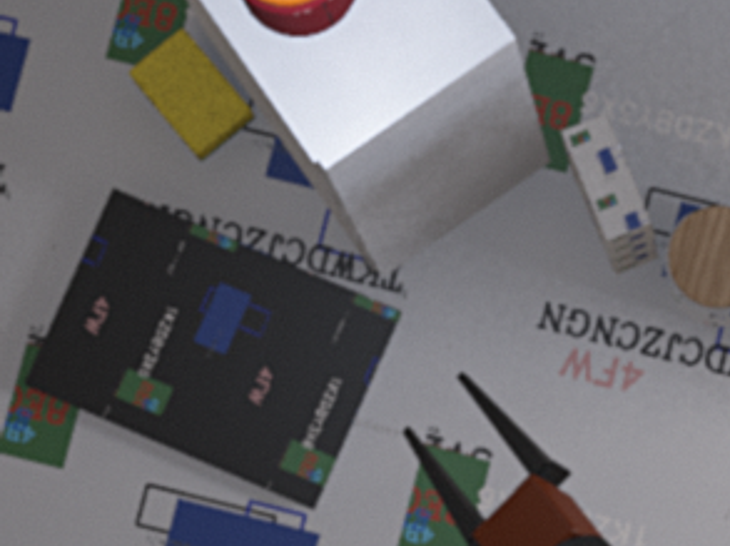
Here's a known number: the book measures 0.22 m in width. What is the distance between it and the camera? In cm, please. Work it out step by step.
Real size ~ 22.0 cm (your figure)
Endpoints: (169, 448), (254, 251)
Size in pixels = sqrt((254 - 169)**2 + (448 - 251)**2) = 215 px
Focal length ~ 5870 px
Depth = focal length * real size / size in pixels = 5870 * 22.0 / 215 = 600.7 cm
